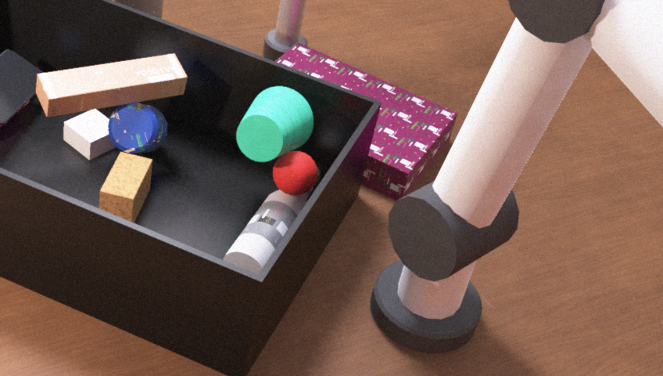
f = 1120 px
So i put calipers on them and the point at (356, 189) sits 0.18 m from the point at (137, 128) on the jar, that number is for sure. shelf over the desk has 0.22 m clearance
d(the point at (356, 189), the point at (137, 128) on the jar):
0.18 m.
